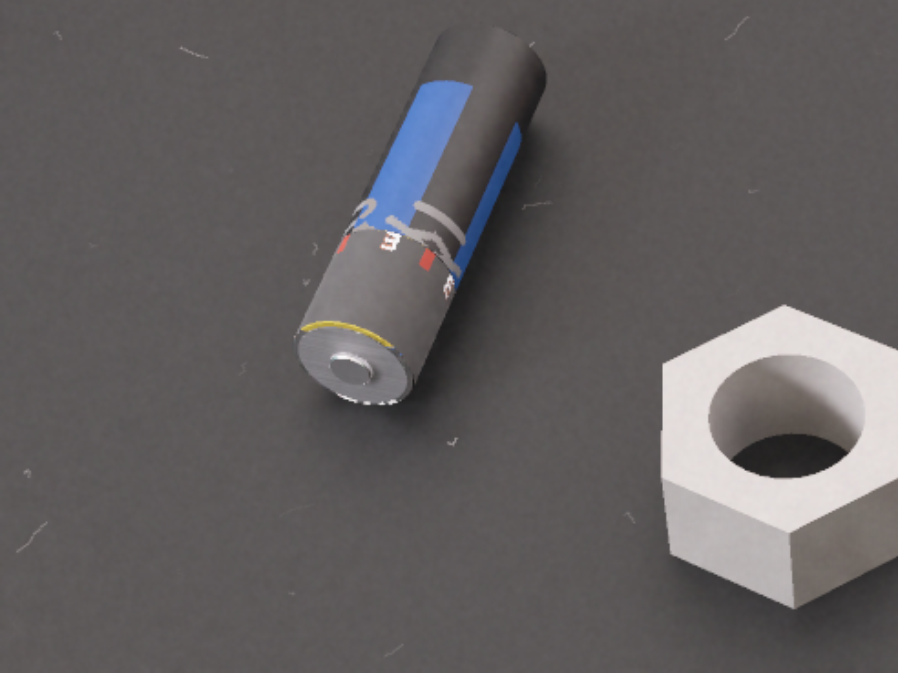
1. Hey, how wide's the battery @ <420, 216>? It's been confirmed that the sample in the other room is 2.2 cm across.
2 cm
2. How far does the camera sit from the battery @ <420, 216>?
52 cm
